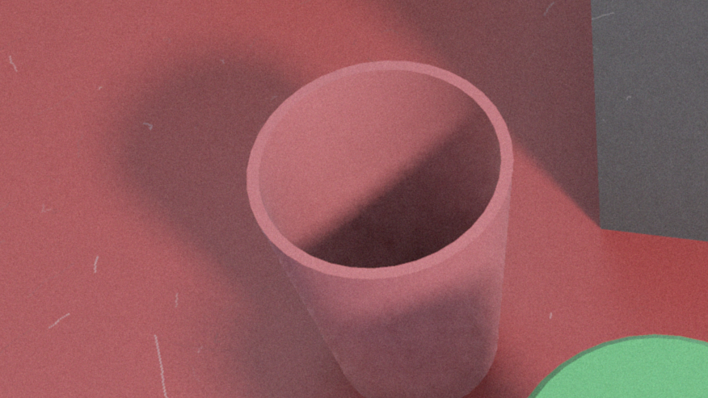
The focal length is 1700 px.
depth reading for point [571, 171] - 20 in
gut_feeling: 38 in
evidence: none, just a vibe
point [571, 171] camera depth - 20 in
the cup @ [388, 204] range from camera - 19 in
